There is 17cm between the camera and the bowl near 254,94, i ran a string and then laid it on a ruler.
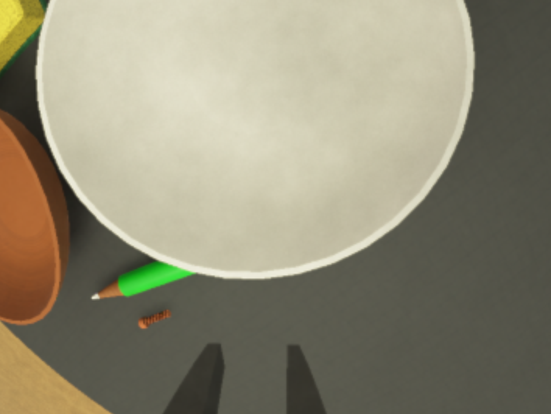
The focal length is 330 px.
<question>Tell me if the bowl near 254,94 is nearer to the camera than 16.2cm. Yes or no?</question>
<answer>no</answer>
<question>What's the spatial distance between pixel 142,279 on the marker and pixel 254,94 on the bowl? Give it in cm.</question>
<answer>13.4</answer>
